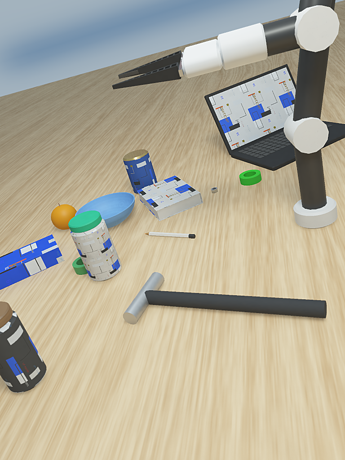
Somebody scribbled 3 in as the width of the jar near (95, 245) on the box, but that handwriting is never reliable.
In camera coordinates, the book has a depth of 41.3 in.
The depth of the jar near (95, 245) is 31.6 in.
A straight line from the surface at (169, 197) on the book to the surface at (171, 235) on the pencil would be 6.1 in long.
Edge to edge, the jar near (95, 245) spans 2.6 in.
